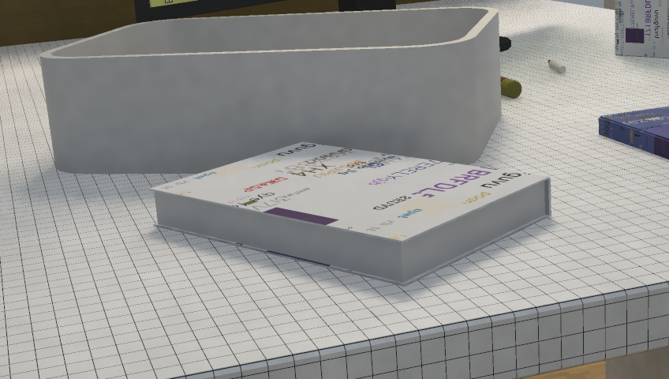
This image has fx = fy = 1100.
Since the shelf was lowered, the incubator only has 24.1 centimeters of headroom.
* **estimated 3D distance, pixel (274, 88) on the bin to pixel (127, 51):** 21.7 centimeters
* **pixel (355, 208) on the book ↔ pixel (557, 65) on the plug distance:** 46.9 centimeters
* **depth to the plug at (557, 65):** 93.4 centimeters
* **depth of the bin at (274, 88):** 65.9 centimeters
